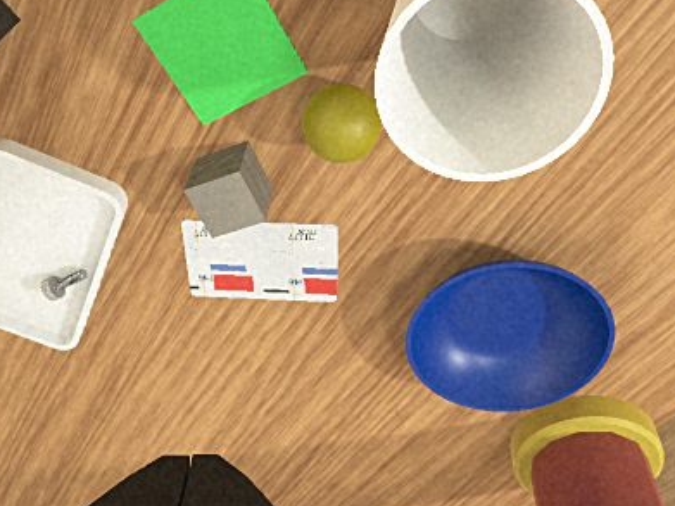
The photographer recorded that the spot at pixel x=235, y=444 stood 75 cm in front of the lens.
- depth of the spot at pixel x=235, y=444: 75 cm
